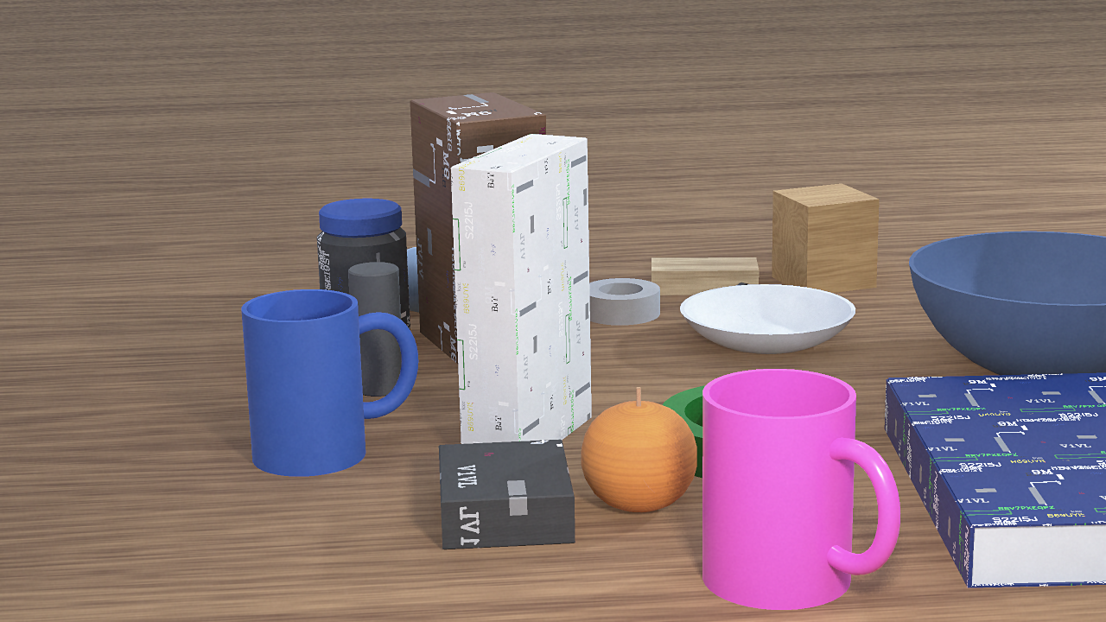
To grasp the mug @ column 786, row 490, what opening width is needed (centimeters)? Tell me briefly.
9.5 cm or so.

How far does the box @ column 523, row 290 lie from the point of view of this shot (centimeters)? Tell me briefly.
The camera is 101.5 cm from the box @ column 523, row 290.

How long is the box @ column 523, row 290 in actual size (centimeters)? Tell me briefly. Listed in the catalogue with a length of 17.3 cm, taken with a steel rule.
Using the given value, 17.3 cm.

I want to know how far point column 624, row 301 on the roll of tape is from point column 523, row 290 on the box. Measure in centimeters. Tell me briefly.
I get 29.2 cm.

